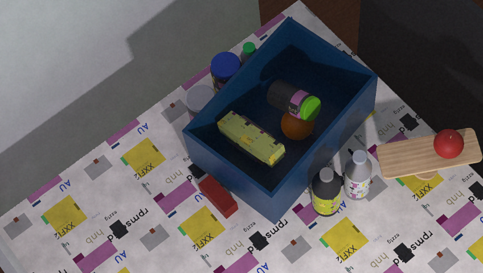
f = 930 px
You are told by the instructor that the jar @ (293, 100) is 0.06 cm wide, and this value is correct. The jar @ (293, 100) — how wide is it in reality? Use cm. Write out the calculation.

0.06 cm can't be right, so I'll go by the picture.
Distance from the camera ≈ 211.8 cm
Edge pixels: (287, 112), (299, 88)
Apparent span = sqrt((299 - 287)^2 + (112 - 88)^2) = 27 px
True span = distance from the camera * apparent span / focal length = 211.8 * 27 / 930 = 6.1 cm
